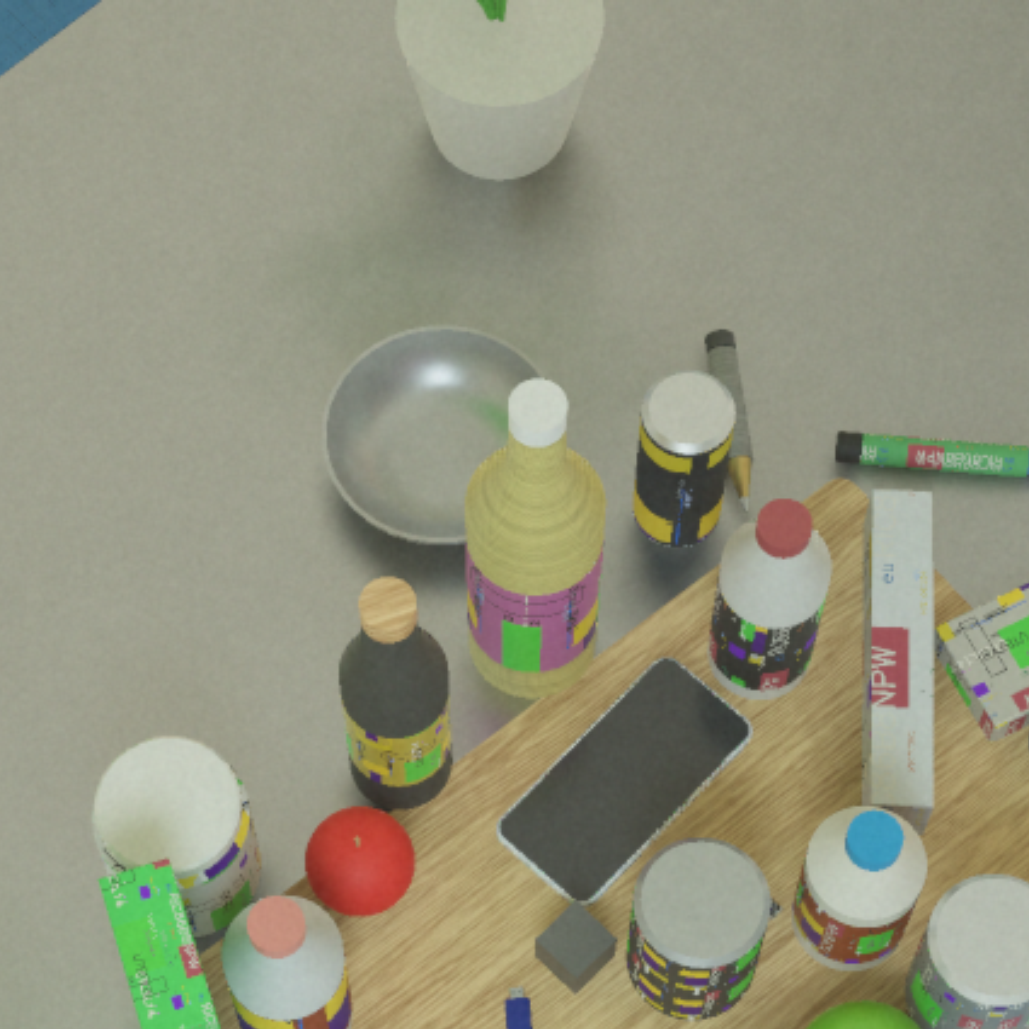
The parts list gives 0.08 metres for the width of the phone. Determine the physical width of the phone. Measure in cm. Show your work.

Physical size ≈ 8.0 cm, as given
So the width is 8.0 cm.
